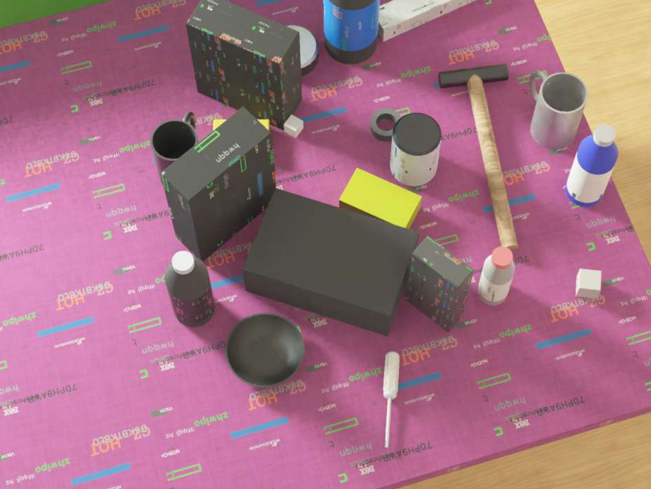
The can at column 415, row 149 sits 2.1 m from the camera.
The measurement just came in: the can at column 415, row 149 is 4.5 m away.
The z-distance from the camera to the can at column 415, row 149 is 4.5 m.
